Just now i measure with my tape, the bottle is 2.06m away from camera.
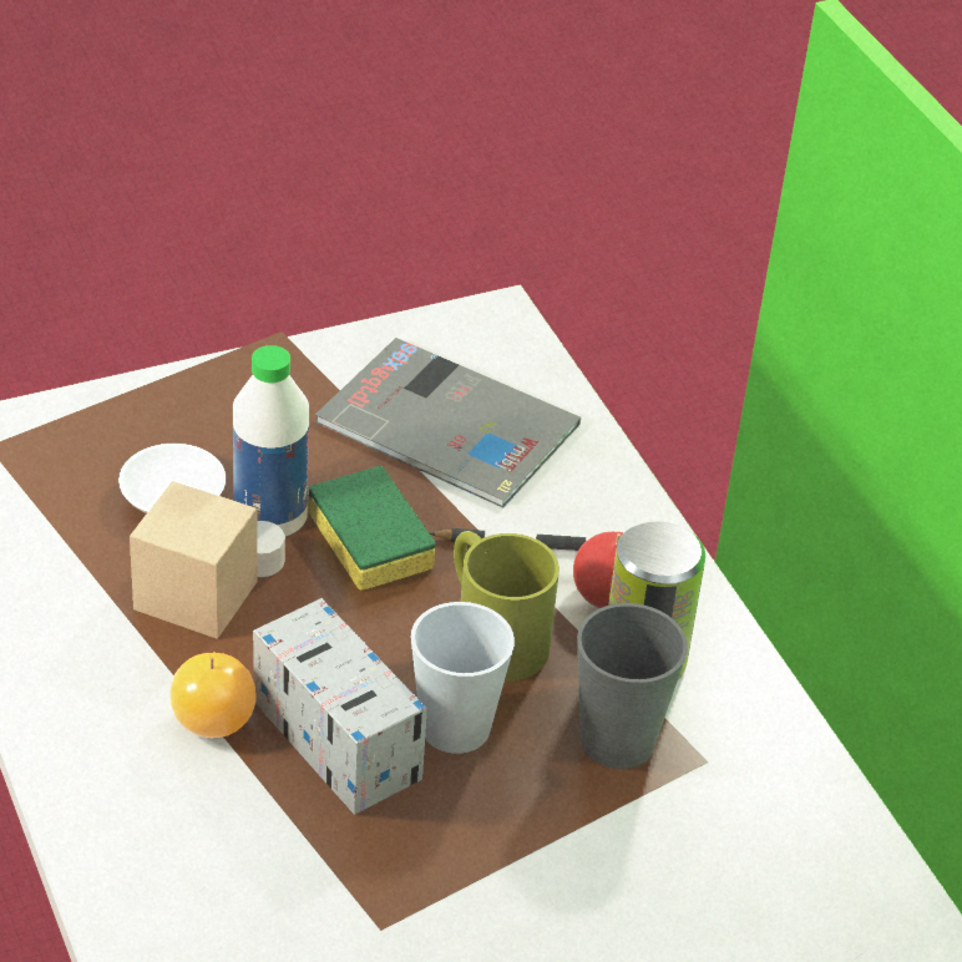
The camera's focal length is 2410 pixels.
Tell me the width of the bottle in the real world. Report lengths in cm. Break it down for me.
Distance from the camera ≈ 206.0 cm, as given
Edge pixels: (233, 441), (308, 441)
Apparent size = 308 - 233 = 75 px
Physical size = distance from the camera * apparent size / focal length = 206.0 * 75 / 2410 = 6.4 cm
